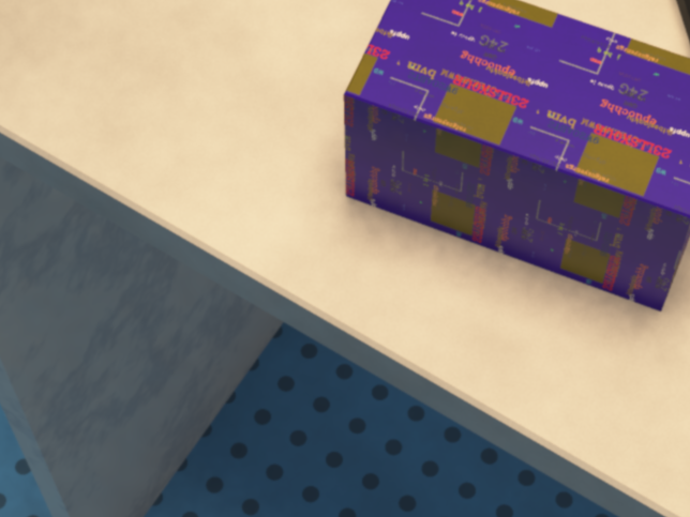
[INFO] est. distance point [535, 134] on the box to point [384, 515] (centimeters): 77.3
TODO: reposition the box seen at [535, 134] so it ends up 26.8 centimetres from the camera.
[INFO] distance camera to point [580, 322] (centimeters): 72.4
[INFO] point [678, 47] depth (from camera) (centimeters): 78
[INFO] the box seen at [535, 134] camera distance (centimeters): 67.1
